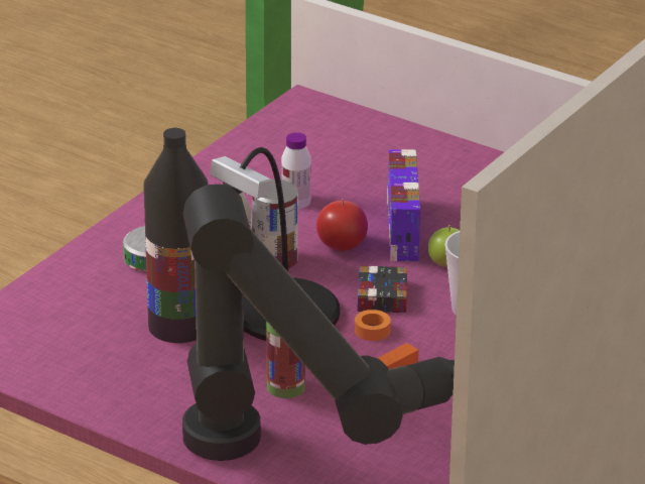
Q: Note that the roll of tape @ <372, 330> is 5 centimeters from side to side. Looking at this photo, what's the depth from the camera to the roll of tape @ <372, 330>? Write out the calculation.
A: Actual size ≈ 5.0 cm (your figure)
Edge pixels: (355, 325), (390, 325)
Size in pixels = 390 − 355 = 35 px
Focal length ≈ 2570 px
Distance = focal length × actual size / size in pixels = 2570 × 5.0 / 35 = 367.1 cm
